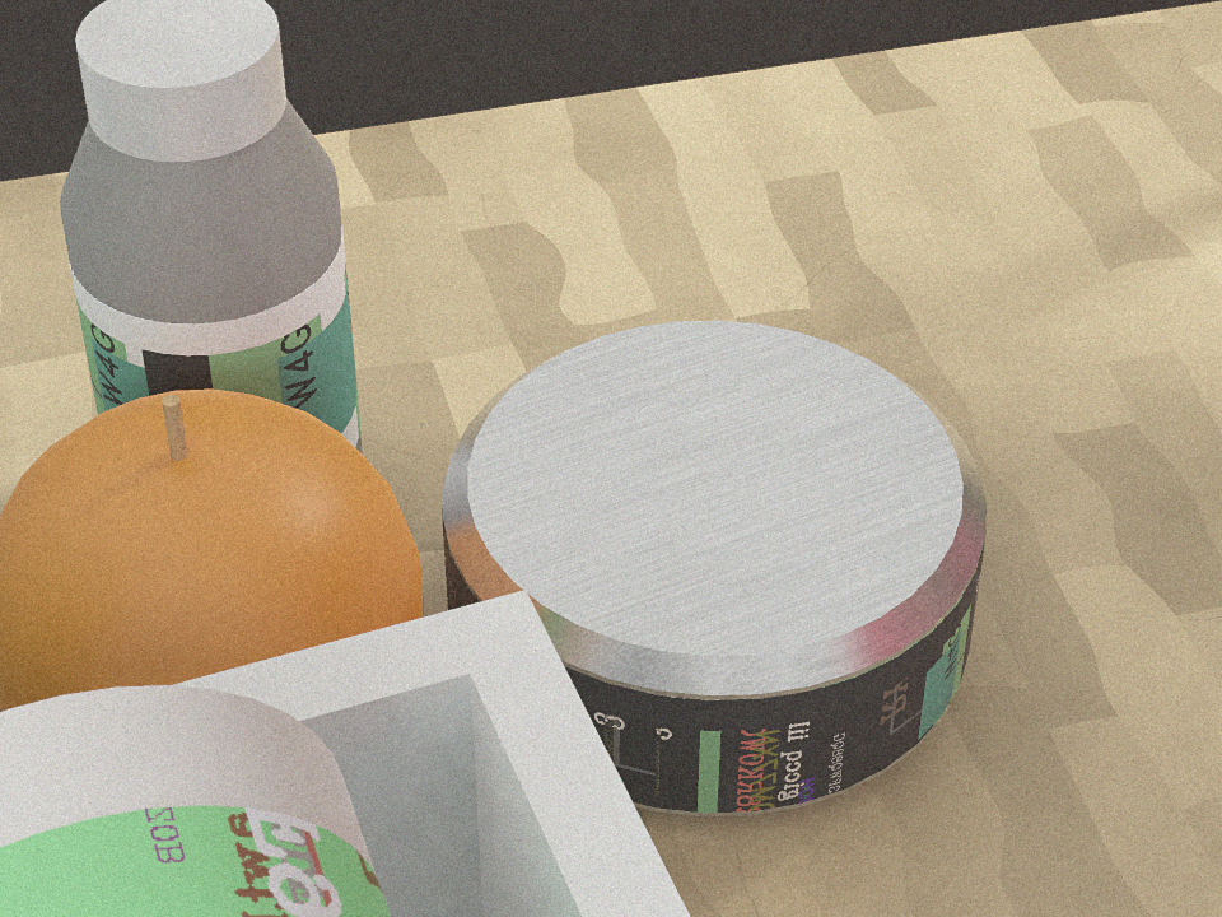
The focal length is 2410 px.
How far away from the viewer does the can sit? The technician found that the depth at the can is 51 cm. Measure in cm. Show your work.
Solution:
Depth ≈ 51.0 cm (from the question)
So the depth is 51.0 cm.
